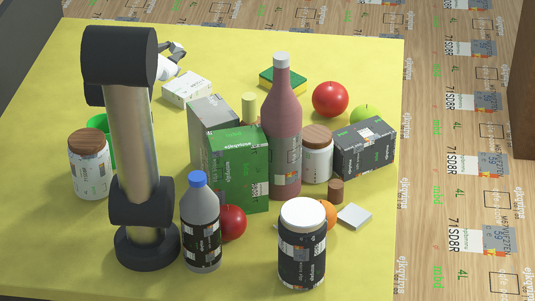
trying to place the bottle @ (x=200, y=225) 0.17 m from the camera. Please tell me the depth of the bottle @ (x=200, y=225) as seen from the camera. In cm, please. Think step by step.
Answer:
Actual span ~ 6.6 cm
Endpoints: (181, 223), (220, 220)
Span in pixels = sqrt((220 - 181)**2 + (223 - 220)**2) = 39 px
Focal length ~ 920 px
Distance = focal length * actual span / span in pixels = 920 * 6.6 / 39 = 155.7 cm
